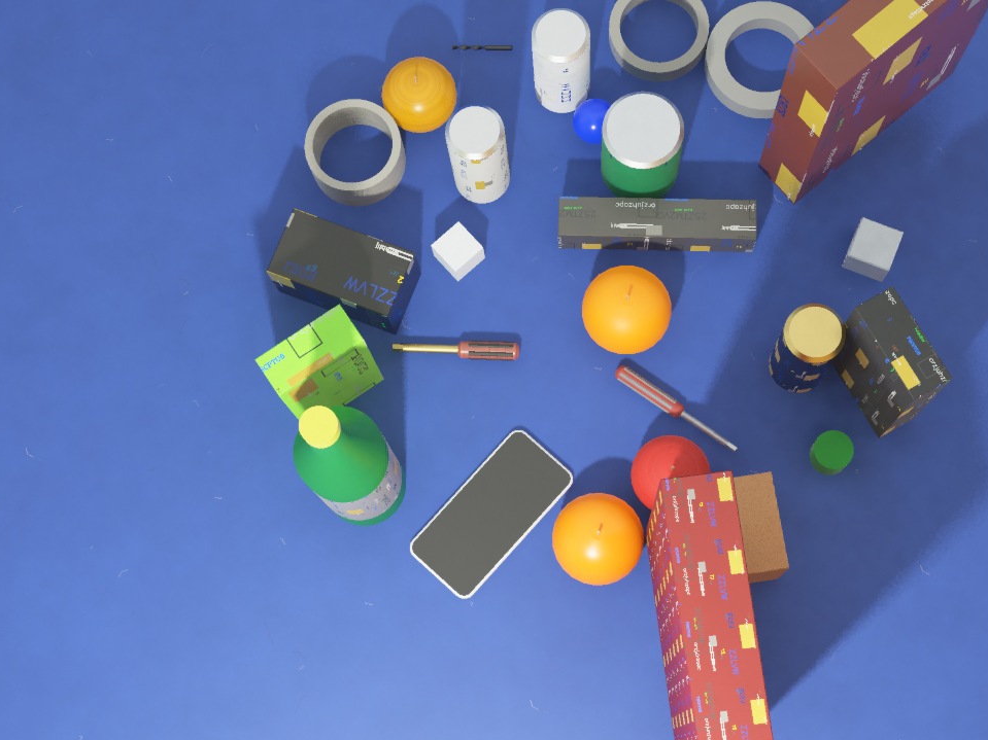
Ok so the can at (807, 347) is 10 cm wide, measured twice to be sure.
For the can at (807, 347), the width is 10 cm.
